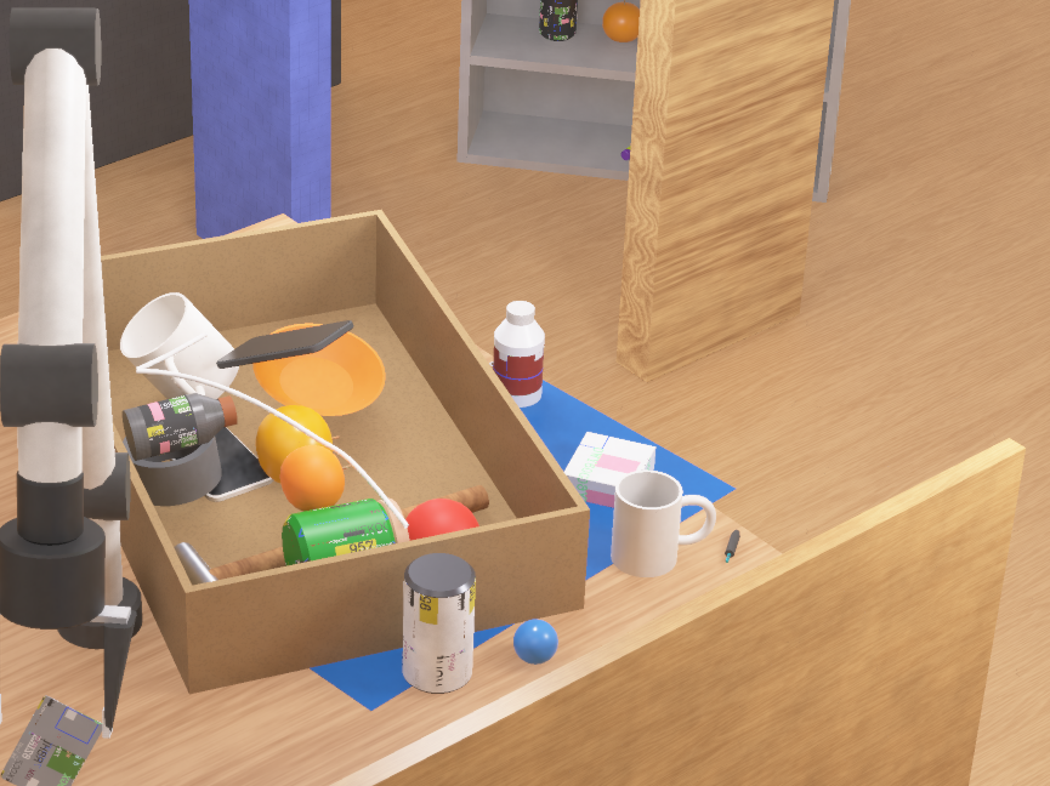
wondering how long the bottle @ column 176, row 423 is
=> 0.11 metres
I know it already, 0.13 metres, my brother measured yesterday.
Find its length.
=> 0.13 metres
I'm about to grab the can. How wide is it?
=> 0.07 metres
